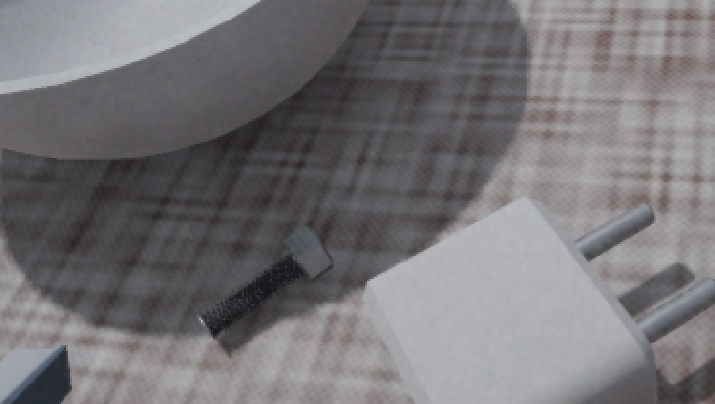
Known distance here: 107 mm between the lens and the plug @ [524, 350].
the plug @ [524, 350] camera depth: 107 mm
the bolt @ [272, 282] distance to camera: 145 mm
